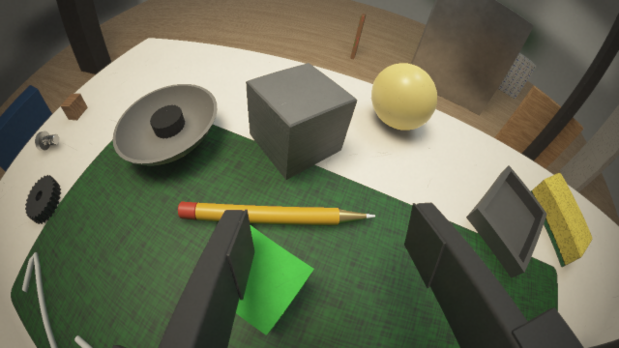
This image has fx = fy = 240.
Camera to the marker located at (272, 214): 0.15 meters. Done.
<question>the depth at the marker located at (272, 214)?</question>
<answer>0.15 meters</answer>
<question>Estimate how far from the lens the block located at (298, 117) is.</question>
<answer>0.139 meters</answer>
